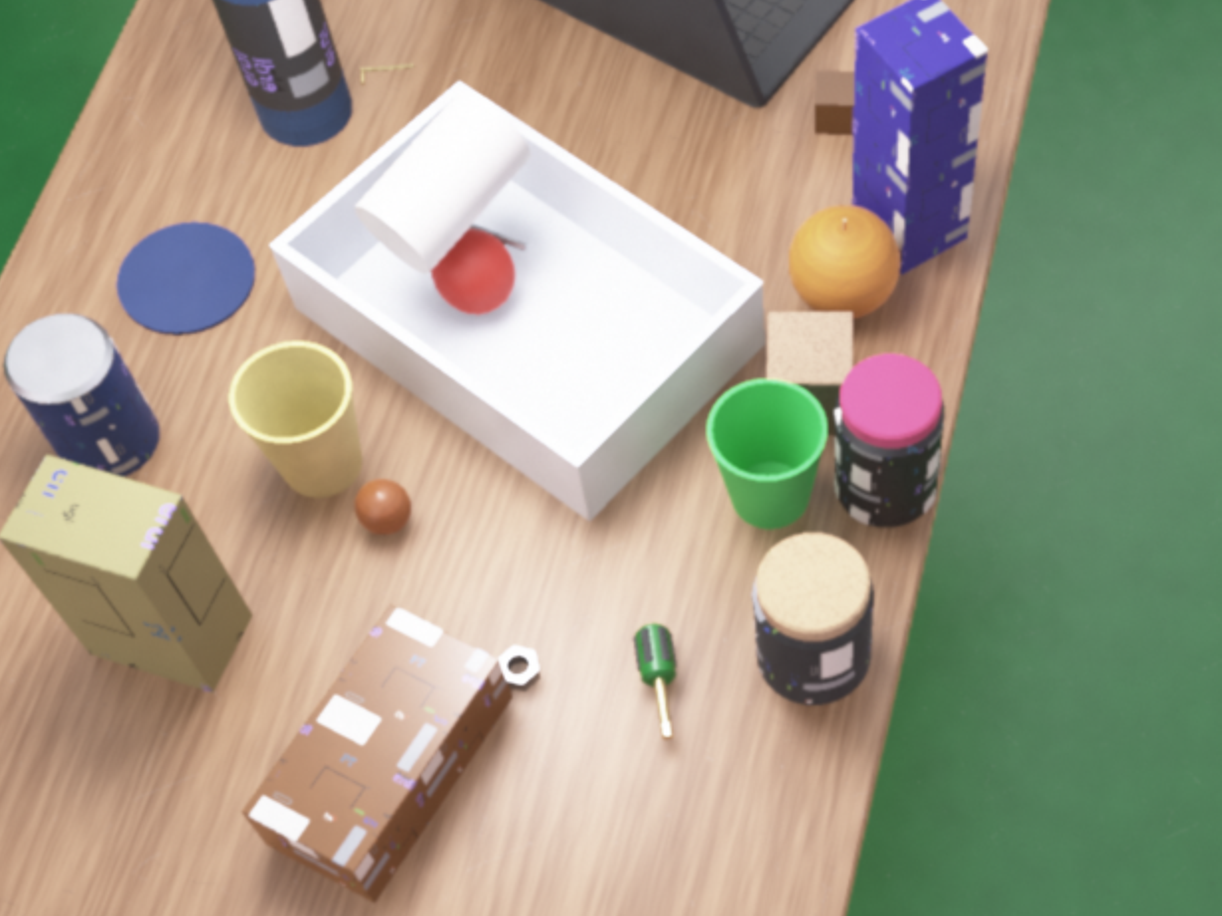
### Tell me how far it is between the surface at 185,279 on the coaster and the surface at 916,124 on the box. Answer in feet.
1.9 feet

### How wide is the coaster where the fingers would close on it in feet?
0.3 feet

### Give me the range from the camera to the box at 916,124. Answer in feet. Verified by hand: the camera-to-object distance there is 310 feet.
Roughly 4.3 feet. The 310 feet figure must have the wrong number or unit.

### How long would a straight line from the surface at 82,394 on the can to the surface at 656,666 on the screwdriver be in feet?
1.4 feet

